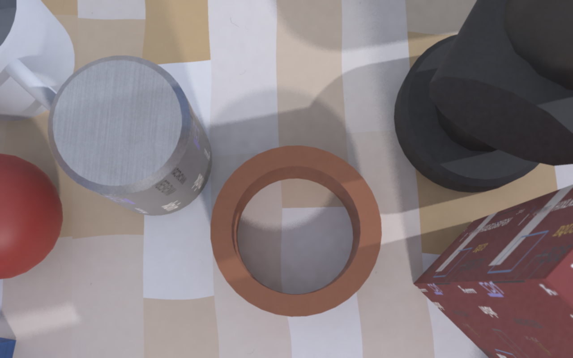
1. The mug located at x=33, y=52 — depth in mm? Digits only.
404
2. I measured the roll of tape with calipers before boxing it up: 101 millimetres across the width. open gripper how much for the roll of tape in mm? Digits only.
101
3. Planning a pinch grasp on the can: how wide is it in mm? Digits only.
73
